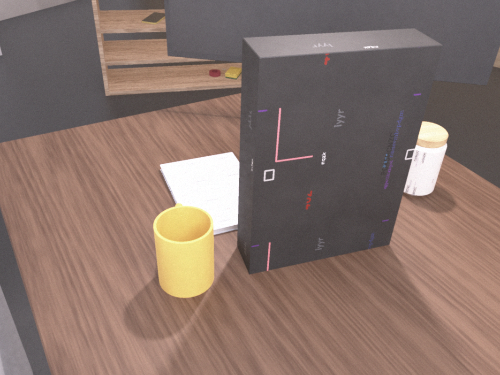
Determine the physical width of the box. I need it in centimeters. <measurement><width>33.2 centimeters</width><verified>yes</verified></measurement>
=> 33.2
